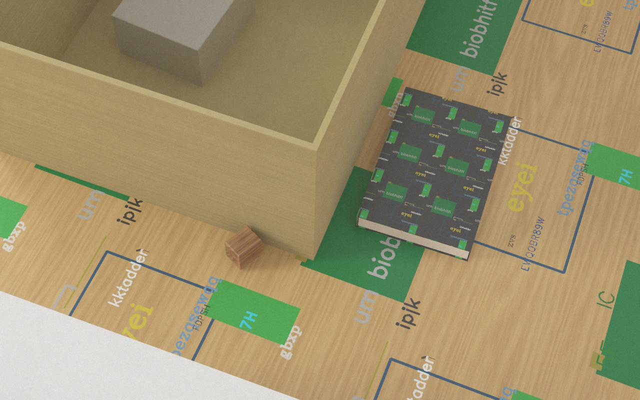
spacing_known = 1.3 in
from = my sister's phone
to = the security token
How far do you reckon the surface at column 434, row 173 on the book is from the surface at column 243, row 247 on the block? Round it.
Approx. 9 in.
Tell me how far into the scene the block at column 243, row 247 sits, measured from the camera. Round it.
Approx. 43 in.
